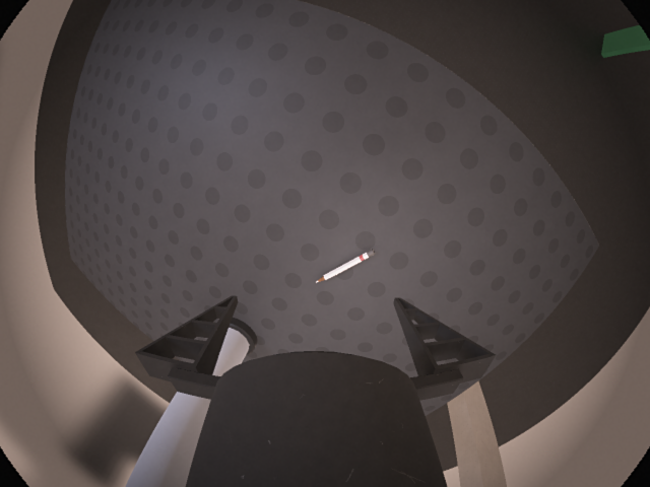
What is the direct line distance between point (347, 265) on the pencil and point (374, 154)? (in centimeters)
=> 15.3 centimetres
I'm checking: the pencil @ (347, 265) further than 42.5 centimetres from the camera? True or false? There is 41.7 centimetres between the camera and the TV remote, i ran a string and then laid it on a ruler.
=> false
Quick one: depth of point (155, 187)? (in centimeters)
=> 33.9 centimetres
